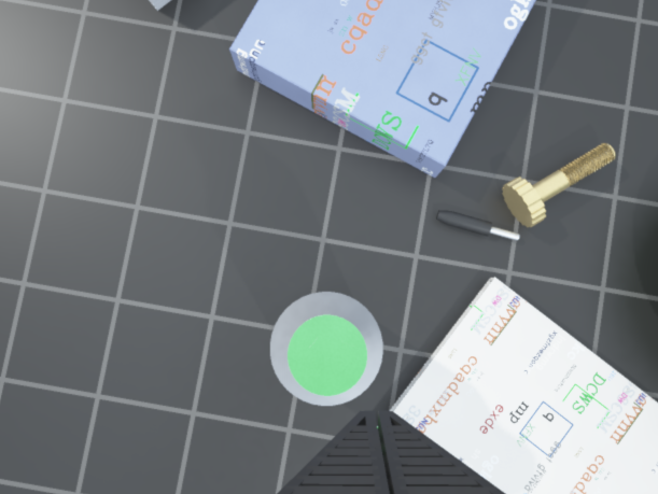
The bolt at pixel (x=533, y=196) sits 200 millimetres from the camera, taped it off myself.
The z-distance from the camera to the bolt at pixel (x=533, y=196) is 200 millimetres.
